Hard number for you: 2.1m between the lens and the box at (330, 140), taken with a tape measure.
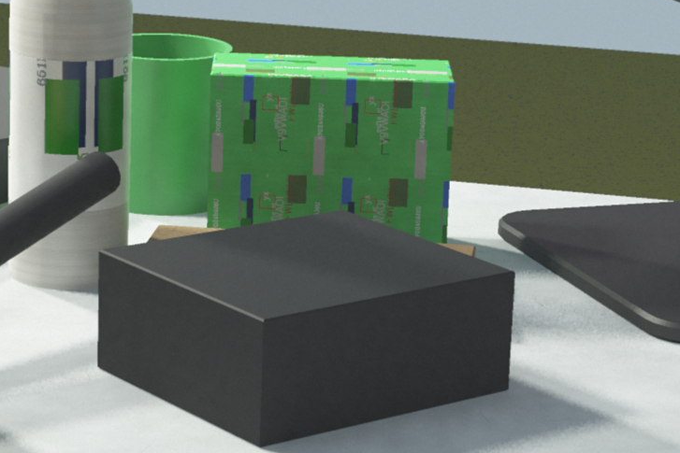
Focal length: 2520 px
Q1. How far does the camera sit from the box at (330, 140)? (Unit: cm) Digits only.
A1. 210

